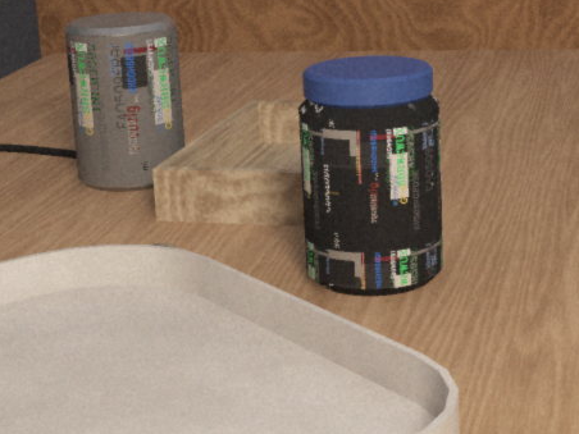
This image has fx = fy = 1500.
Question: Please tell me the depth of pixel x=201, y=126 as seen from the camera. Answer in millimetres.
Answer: Maybe 1181 millimeters.

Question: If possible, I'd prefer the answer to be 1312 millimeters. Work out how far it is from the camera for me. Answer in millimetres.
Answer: Around 1181 millimeters.

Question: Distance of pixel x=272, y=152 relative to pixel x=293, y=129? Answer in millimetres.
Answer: Close to 32 millimeters.

